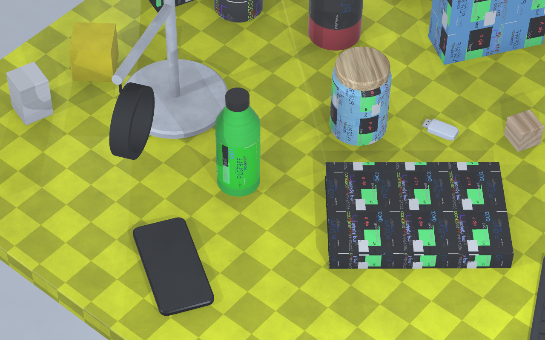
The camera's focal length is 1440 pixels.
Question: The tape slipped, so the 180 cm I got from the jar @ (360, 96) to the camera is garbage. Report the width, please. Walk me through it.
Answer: Distance ~ 187.5 cm
Endpoints: (331, 94), (389, 97)
Size in pixels = sqrt((389 - 331)**2 + (97 - 94)**2) = 58 px
Actual size = distance * size in pixels / focal length = 187.5 * 58 / 1440 = 7.6 cm
